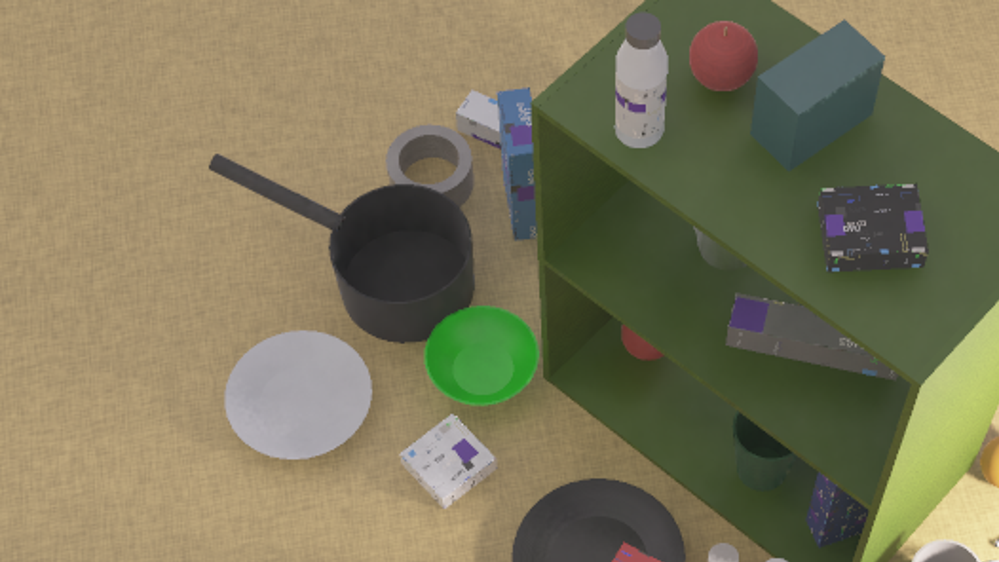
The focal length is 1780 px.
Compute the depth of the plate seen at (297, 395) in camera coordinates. 2.12 meters
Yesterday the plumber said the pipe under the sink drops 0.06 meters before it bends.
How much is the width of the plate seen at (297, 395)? 0.17 meters
